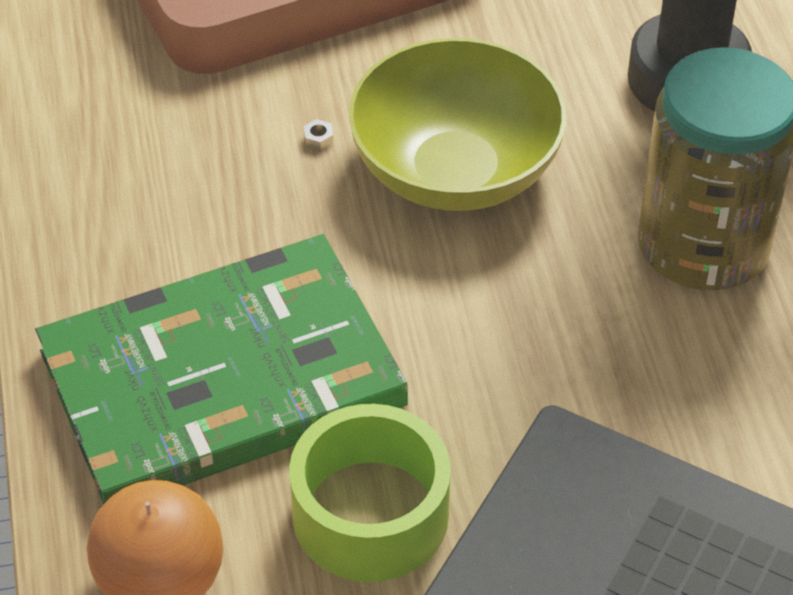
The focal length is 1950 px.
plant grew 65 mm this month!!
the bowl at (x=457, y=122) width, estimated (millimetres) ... 145
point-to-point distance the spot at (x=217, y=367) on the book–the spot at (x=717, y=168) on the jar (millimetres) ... 331
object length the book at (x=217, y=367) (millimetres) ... 200
